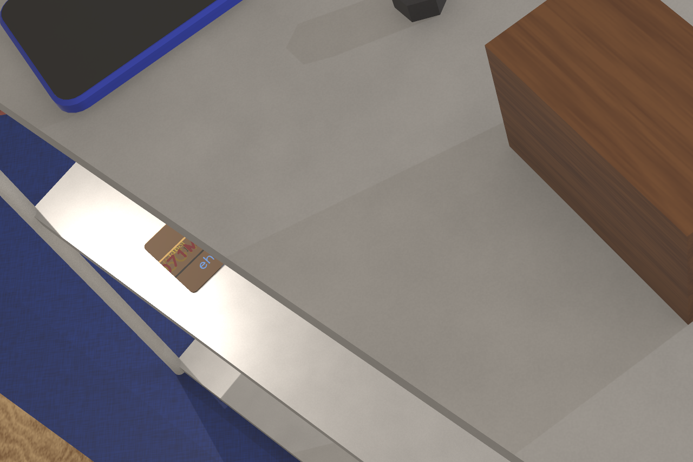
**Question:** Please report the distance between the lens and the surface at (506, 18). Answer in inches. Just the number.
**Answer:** 17.6

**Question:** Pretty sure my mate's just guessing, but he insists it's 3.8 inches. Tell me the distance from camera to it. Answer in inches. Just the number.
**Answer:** 17.6

